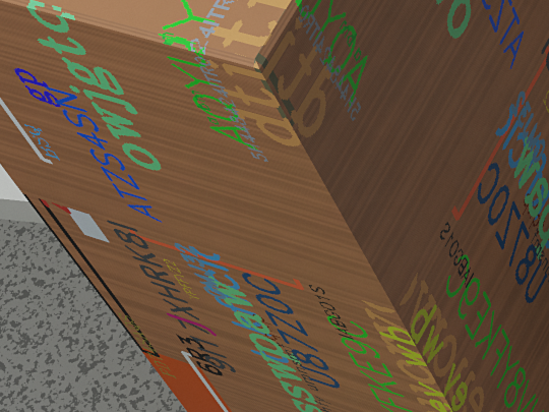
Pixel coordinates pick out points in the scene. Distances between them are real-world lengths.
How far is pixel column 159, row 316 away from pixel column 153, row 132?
Approx. 6.9 centimeters.
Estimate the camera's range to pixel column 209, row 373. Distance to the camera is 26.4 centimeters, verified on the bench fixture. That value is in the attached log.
26.4 centimeters.
